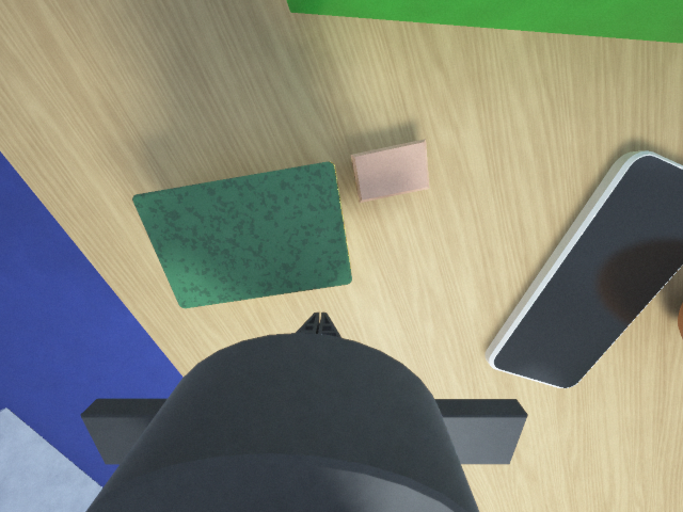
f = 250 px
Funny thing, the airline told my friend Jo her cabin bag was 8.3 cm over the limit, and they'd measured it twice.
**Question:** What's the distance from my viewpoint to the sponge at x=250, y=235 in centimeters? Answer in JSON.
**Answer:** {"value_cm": 11}

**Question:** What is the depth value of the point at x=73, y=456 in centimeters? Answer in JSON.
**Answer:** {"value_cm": 113.7}

